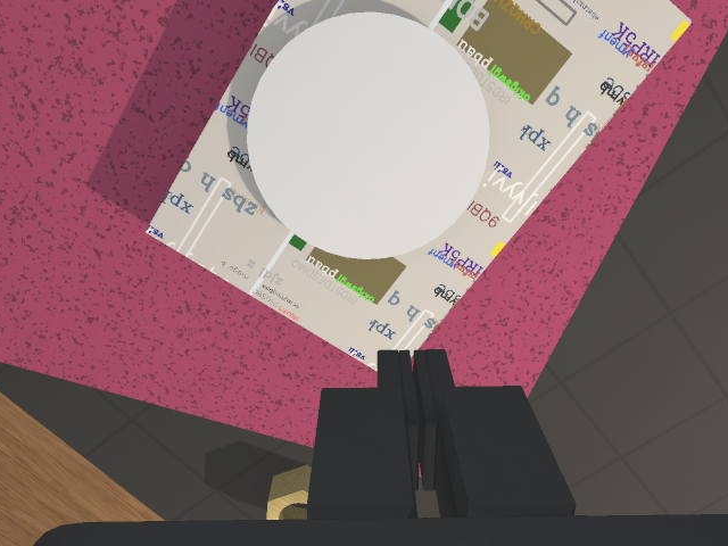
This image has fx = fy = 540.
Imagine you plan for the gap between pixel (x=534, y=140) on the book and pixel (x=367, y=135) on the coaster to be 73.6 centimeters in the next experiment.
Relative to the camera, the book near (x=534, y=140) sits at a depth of 19.7 centimeters.
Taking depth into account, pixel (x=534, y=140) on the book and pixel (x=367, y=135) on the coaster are 6.1 centimeters apart.
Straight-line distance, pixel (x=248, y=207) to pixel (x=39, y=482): 156.9 centimeters.
